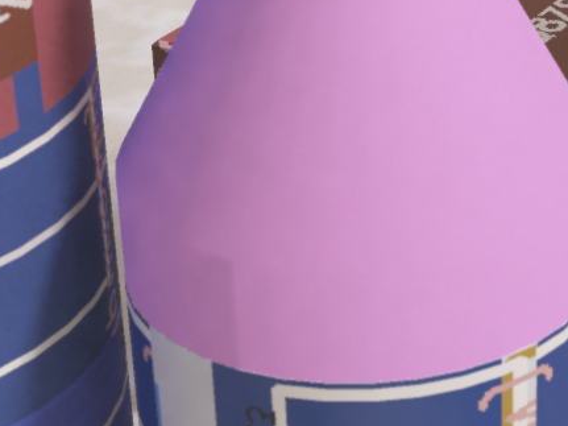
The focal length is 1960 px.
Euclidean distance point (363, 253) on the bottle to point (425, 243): 0.7 centimeters
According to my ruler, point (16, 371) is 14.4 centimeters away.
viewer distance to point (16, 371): 14.4 centimeters
